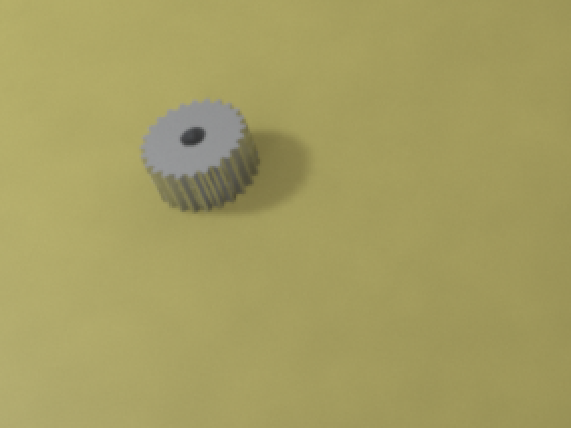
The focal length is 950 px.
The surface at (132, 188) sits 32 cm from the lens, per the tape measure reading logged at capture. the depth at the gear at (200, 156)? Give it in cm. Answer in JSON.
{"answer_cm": 29.7}
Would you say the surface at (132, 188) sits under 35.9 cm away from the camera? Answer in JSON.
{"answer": true}
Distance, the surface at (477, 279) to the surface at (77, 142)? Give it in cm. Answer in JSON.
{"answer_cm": 15.6}
